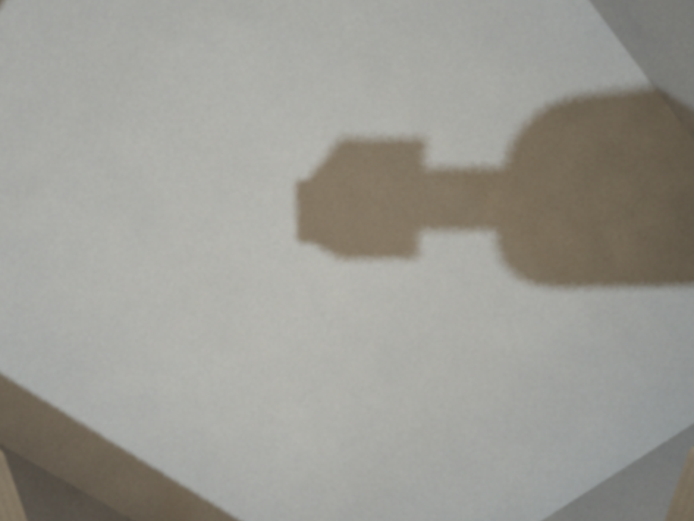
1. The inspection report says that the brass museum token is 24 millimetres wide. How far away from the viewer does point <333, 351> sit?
213 millimetres
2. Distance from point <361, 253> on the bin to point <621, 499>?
137 millimetres
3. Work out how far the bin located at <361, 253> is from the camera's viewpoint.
196 millimetres
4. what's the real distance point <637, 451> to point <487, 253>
106 millimetres
